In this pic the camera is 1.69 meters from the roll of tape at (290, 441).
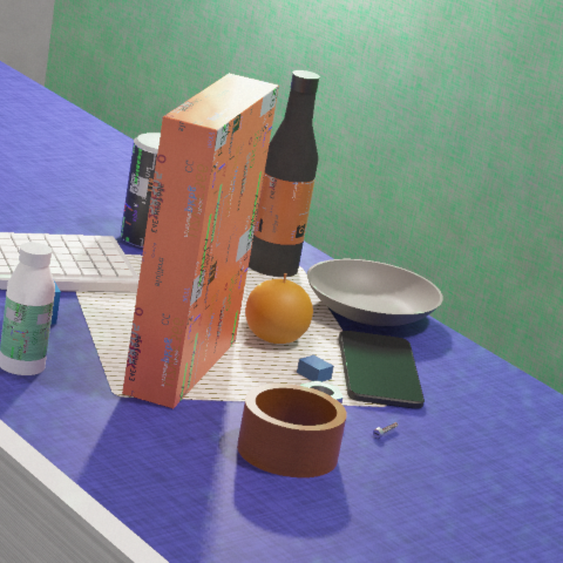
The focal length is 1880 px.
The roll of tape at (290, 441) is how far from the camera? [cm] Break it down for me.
Distance ≈ 169.0 cm (your figure)
There's nothing to calculate: the depth is 169.0 cm.
